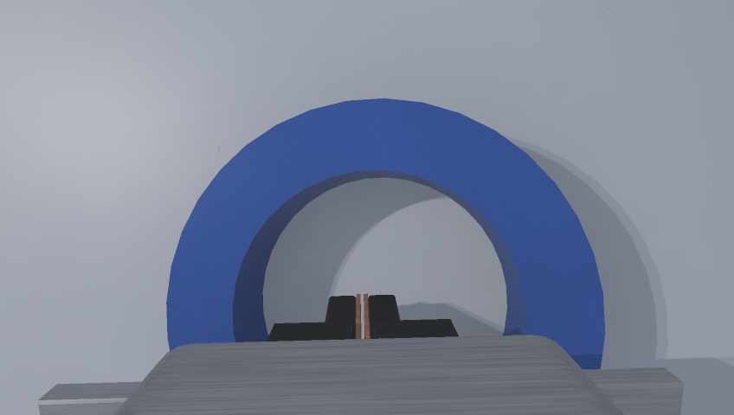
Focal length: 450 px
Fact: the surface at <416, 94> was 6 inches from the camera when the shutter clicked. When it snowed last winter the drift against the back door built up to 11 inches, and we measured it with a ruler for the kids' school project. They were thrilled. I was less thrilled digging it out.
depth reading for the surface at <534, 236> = 5 inches
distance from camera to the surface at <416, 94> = 6 inches
